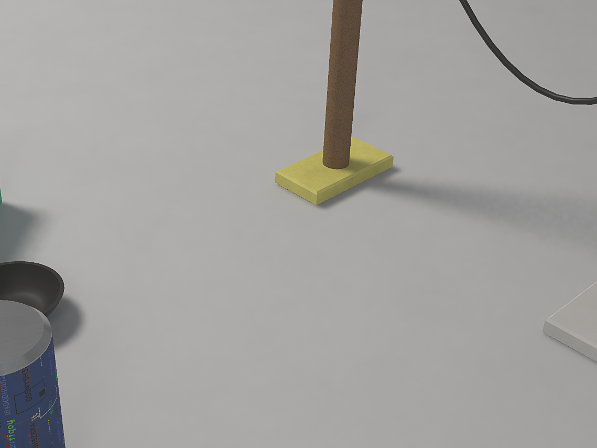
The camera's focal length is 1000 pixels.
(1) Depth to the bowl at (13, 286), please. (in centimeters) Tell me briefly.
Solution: 77.6 centimetres from the camera.
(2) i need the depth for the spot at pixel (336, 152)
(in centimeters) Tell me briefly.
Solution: Roughly 93 centimetres from the viewpoint.
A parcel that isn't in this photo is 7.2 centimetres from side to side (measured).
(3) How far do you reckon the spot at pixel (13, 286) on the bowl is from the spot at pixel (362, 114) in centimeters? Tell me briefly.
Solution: Around 44.7 centimetres.
